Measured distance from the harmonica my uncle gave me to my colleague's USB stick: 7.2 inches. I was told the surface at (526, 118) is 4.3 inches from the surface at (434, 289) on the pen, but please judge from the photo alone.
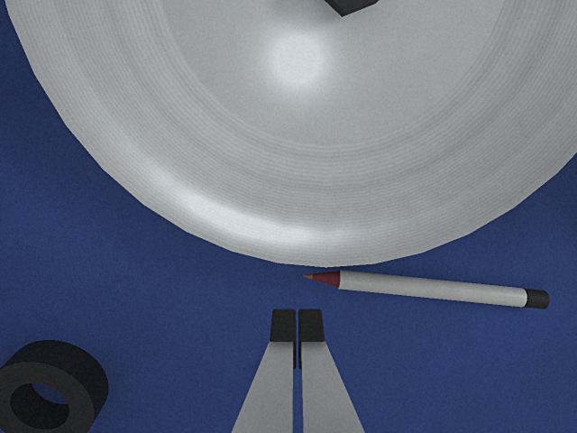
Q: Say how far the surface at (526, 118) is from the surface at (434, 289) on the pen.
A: Around 3.6 inches
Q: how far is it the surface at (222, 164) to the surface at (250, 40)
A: Around 2.2 inches
